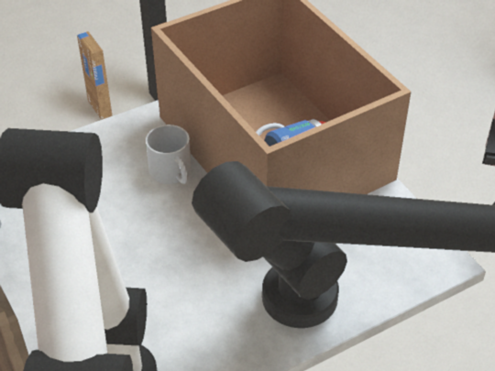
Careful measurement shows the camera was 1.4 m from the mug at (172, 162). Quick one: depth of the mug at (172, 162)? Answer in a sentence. It's 1.4 m away.
